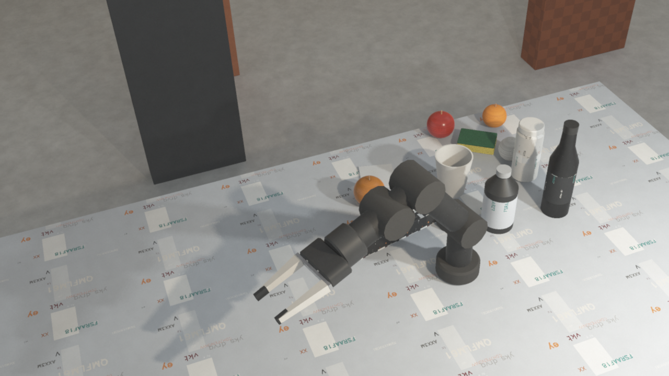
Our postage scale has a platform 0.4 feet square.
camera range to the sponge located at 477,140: 6 feet
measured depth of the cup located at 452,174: 5.5 feet
